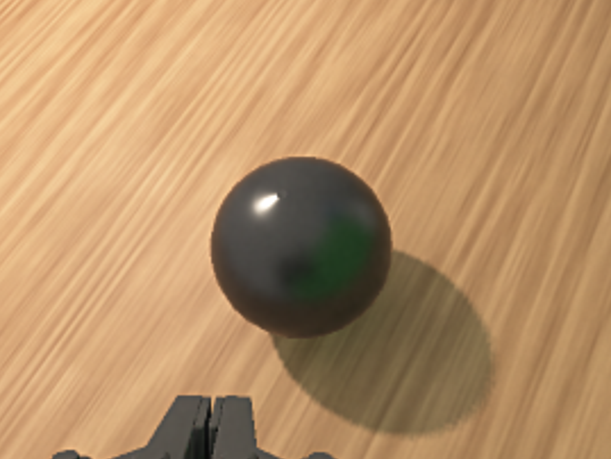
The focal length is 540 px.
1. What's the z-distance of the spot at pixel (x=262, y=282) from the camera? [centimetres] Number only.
16.4
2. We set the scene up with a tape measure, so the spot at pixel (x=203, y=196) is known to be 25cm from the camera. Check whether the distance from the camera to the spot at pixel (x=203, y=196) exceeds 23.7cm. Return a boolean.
true
